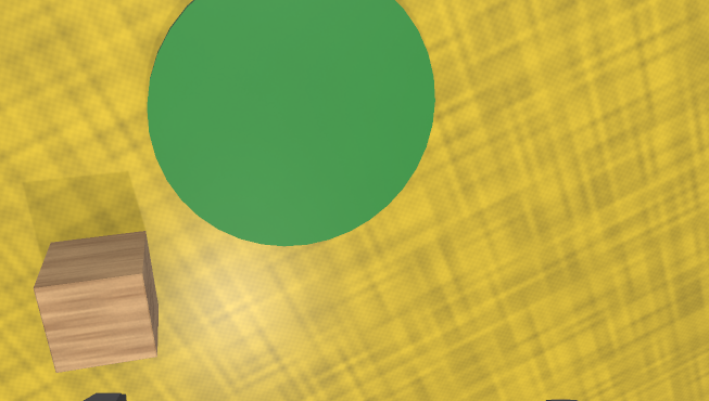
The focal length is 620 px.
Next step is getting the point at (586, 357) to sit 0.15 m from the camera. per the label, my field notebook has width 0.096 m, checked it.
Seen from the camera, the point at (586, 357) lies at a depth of 0.279 m.
